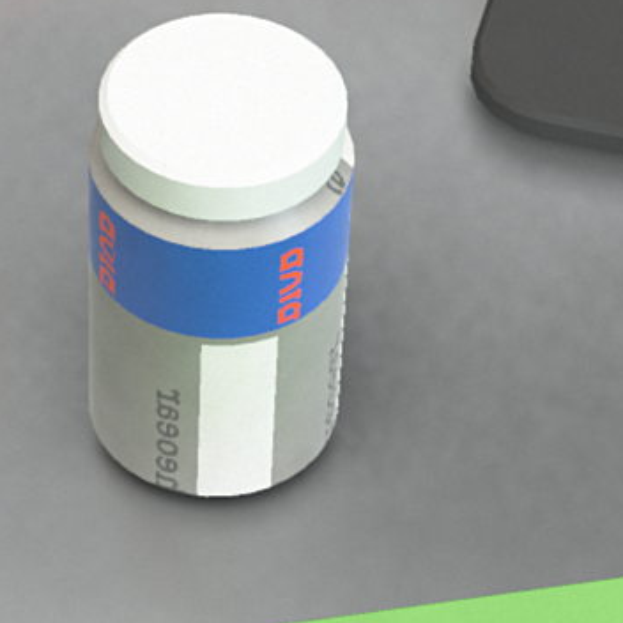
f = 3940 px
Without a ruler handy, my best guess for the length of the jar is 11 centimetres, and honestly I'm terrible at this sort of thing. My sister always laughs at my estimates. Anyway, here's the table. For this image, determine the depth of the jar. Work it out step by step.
True size ≈ 12.2 cm
Edges: (221, 15), (221, 494)
Size in the image = 494 − 15 = 479 px
Distance from the camera = focal length × true size ÷ size in the image = 3940 × 12.2 ÷ 479 = 100.4 cm
